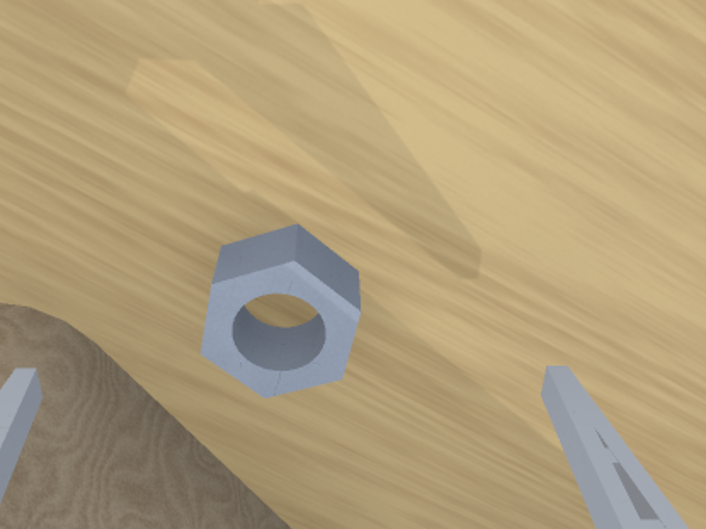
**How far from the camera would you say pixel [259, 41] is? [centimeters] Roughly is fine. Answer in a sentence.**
The camera depth at pixel [259, 41] is 15 cm.

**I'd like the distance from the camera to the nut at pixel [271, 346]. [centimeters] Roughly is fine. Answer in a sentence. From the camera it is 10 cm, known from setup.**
The distance between the lens and the nut at pixel [271, 346] is 10 cm.

